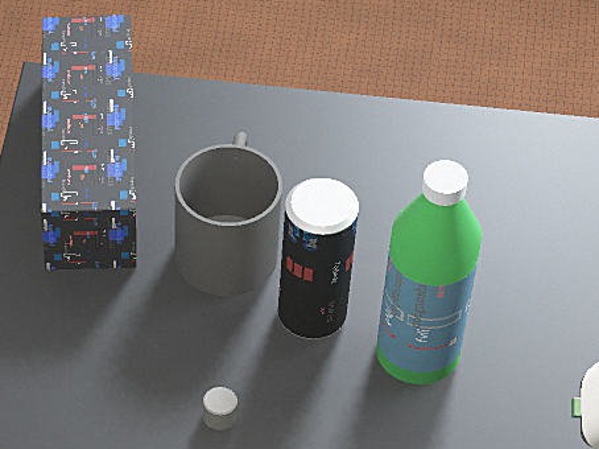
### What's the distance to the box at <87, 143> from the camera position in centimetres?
about 173 cm

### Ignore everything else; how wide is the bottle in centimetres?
about 6 cm

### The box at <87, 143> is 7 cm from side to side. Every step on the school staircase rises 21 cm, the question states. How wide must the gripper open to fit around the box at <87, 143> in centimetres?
7 cm

